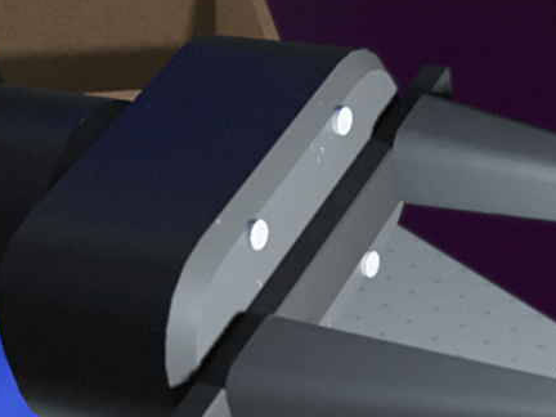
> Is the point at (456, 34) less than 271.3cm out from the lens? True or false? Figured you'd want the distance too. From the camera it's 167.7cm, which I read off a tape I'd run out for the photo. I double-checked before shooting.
true
